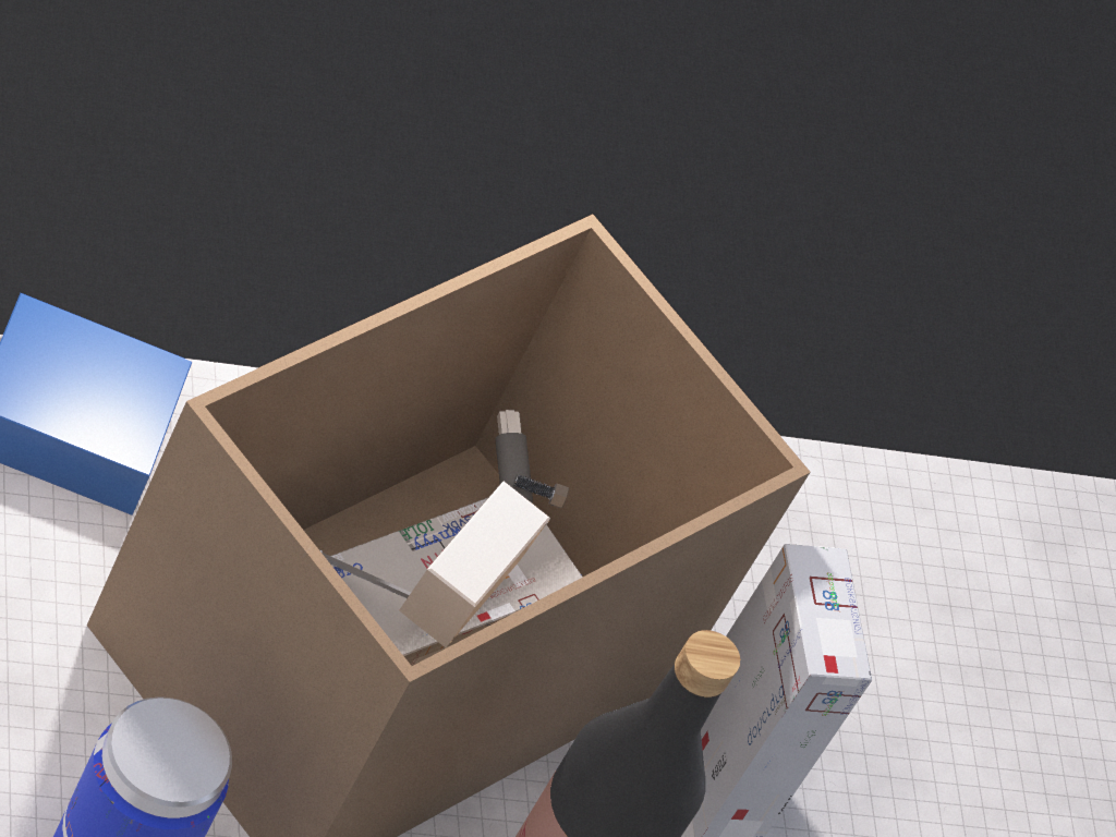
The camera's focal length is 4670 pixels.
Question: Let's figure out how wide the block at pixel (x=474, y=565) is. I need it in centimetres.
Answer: roughly 3 centimetres

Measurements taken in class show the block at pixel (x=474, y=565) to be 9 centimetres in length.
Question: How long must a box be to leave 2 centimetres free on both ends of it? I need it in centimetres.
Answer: 13 centimetres

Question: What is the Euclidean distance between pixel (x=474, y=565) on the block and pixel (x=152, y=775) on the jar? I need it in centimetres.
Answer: roughly 21 centimetres

